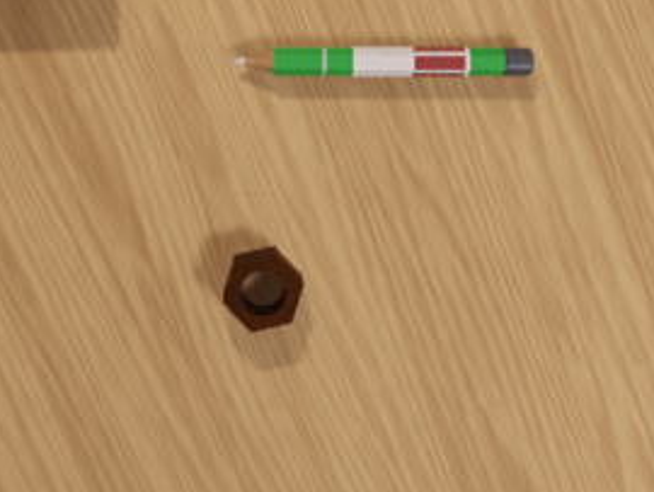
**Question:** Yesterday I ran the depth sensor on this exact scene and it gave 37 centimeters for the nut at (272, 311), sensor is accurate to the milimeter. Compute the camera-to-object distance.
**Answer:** 37 centimeters.

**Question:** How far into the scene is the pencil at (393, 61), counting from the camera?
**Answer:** 35.4 centimeters.

